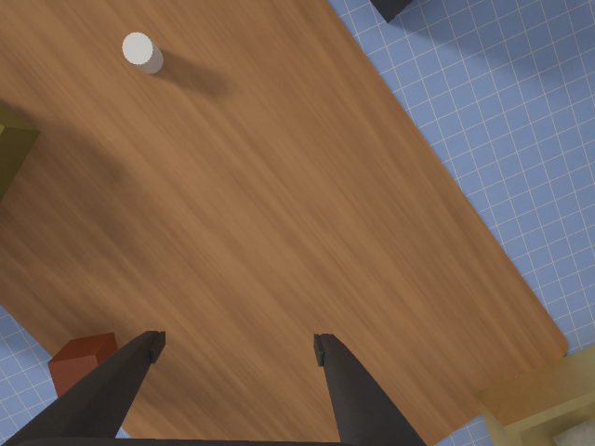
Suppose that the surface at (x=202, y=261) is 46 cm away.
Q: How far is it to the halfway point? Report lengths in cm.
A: It works out to 23 cm.
